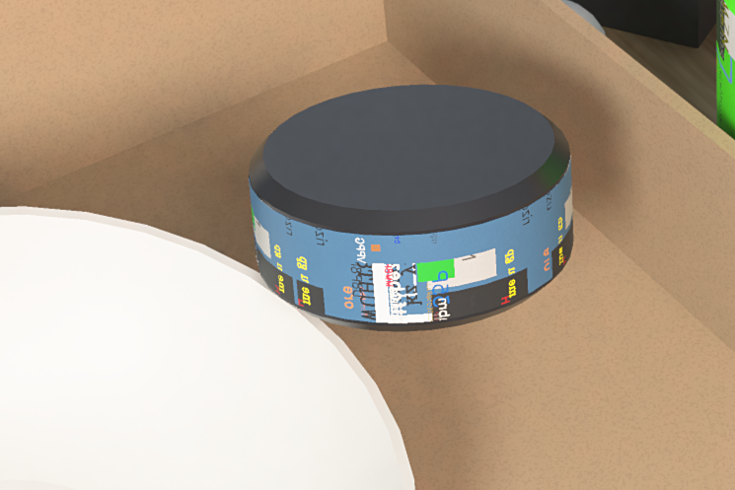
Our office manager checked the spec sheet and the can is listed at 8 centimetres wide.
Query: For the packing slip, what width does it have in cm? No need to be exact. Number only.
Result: 8
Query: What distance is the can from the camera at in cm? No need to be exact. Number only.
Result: 57
